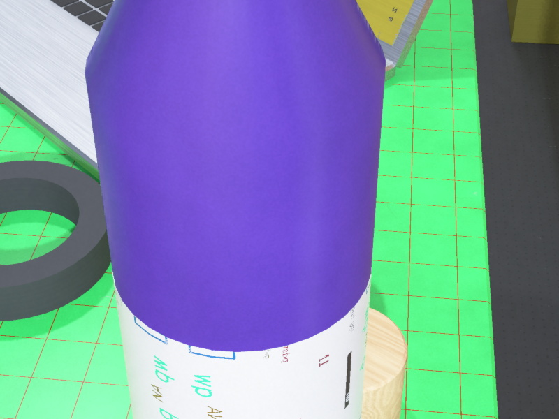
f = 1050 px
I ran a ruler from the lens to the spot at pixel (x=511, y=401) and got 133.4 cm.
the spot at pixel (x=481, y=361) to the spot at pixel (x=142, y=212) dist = 24.3 cm
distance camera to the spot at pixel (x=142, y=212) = 26.1 cm
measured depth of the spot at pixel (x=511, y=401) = 133.4 cm
